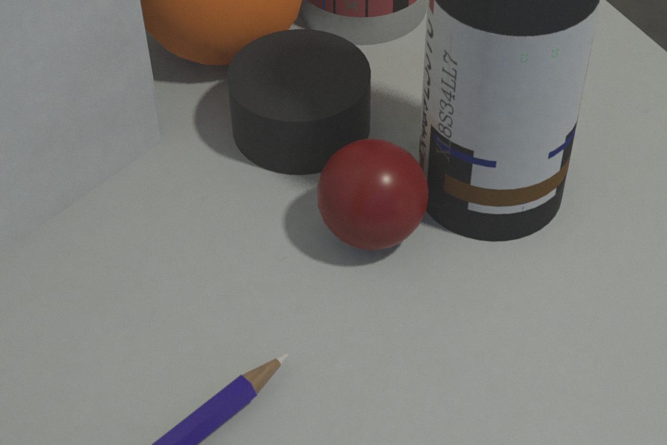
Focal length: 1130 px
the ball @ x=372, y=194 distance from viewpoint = 38 cm
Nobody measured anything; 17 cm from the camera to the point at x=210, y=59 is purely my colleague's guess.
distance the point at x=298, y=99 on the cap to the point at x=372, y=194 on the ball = 6 cm
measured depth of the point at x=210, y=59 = 46 cm
